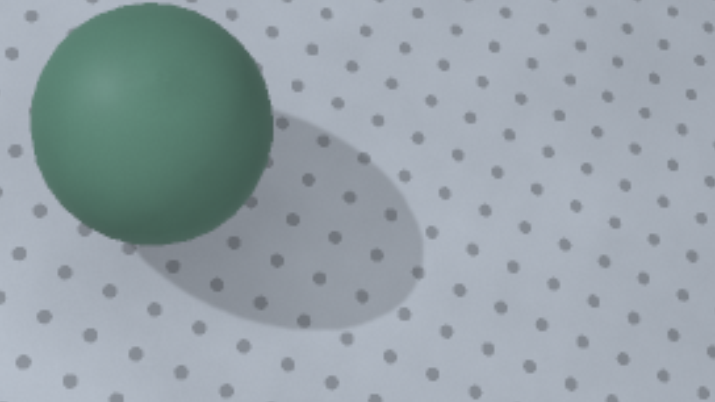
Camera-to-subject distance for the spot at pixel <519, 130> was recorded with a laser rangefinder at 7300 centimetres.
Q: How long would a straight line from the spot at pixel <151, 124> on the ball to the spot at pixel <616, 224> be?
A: 16.5 centimetres or so.
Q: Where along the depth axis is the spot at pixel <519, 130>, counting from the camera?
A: 7300 centimetres can't be right. It looks like about 32.1 centimetres.
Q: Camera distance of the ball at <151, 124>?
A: Approximately 22.3 centimetres.
